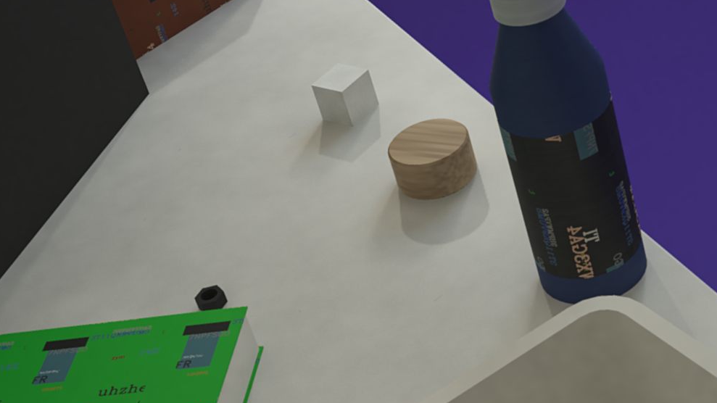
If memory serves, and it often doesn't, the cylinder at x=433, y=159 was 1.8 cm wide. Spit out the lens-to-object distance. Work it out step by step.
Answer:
True size ≈ 4.1 cm
Opposite edges: (393, 170), (472, 147)
Apparent size = √((472 - 393)² + (170 - 147)²) = 82 px
Focal length ≈ 1620 px
Depth = focal length × true size / apparent size = 1620 × 4.1 / 82 = 81.0 cm
